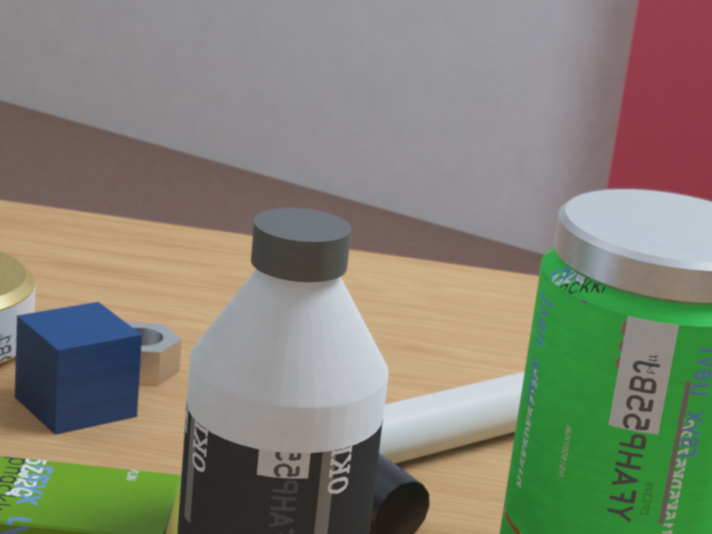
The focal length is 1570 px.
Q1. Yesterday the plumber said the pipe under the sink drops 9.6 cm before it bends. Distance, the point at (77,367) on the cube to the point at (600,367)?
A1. 24.2 cm

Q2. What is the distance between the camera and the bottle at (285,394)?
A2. 46.9 cm

